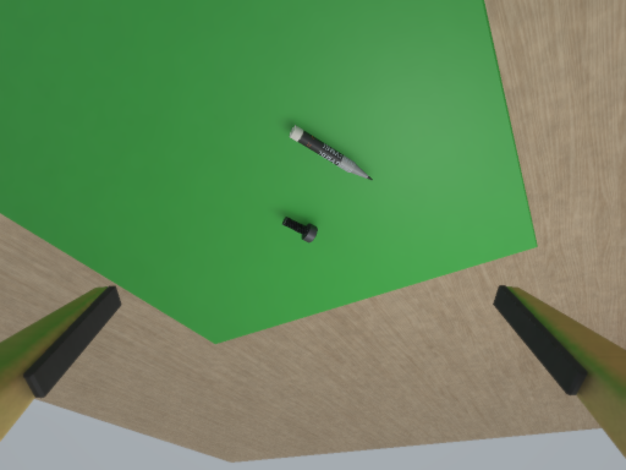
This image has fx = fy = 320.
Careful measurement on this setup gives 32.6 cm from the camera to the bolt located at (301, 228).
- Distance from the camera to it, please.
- 32.6 cm
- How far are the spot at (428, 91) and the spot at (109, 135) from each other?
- 26.7 cm
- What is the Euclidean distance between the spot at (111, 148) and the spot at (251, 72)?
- 15 cm
